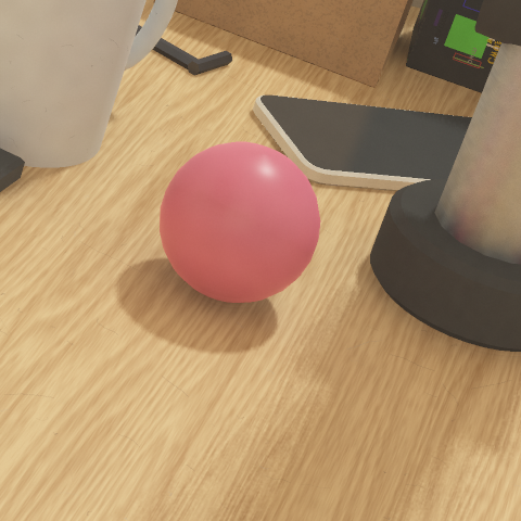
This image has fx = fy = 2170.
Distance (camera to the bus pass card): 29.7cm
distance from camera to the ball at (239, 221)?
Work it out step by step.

Real span ≈ 6.5 cm
Edge pixels: (183, 166), (295, 278)
Span in pixels = √((295 − 183)² + (278 − 166)²) = 158 px
Distance = focal length × real span ÷ span in pixels = 2170 × 6.5 ÷ 158 = 89.3 cm
